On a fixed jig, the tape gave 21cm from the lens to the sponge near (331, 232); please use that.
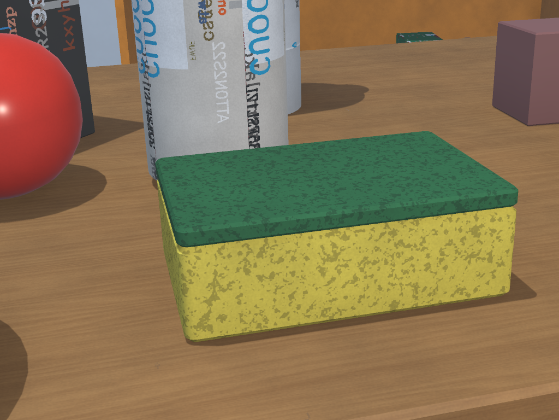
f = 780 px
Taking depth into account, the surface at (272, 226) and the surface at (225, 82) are 10.7cm apart.
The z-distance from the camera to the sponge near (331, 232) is 21cm.
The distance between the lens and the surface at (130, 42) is 129.3cm.
